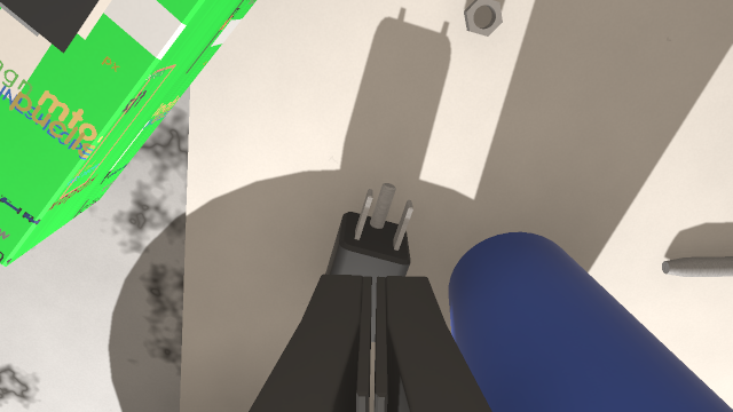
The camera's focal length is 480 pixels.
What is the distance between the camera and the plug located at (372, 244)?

0.15 m

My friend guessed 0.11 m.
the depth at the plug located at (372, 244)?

0.15 m

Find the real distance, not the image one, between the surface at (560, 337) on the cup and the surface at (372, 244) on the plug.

0.06 m

